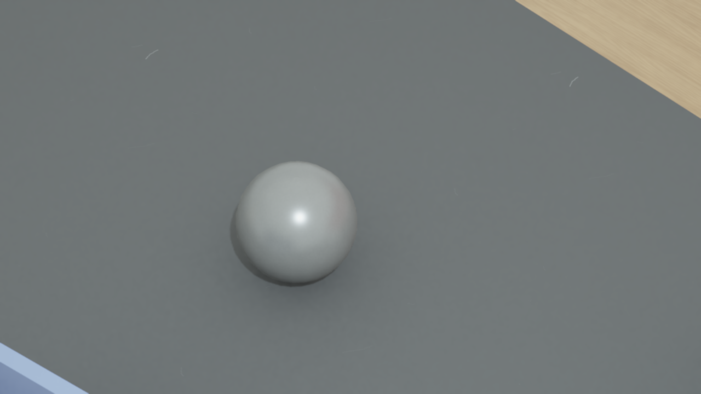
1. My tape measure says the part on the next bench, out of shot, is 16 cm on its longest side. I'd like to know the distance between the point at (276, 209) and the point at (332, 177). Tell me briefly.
Around 3.3 cm.
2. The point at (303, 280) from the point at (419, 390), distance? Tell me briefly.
My estimate is 7.3 cm.
